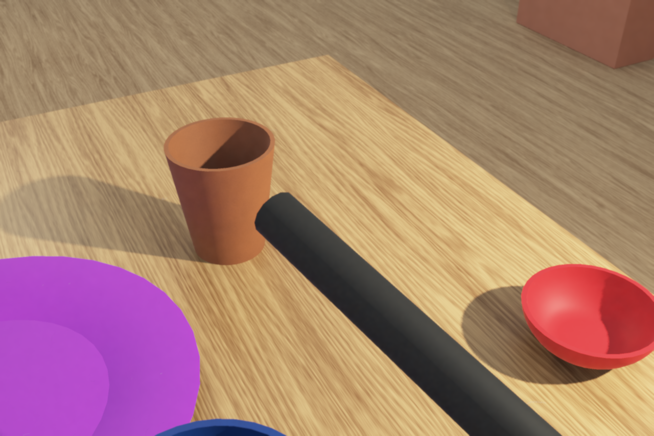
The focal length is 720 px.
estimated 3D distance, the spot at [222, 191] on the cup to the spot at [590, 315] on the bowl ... 24 centimeters
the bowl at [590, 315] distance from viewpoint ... 45 centimeters
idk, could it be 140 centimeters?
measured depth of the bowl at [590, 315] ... 45 centimeters
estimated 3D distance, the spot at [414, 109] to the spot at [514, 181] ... 47 centimeters
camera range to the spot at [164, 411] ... 38 centimeters
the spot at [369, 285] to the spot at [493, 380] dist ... 6 centimeters
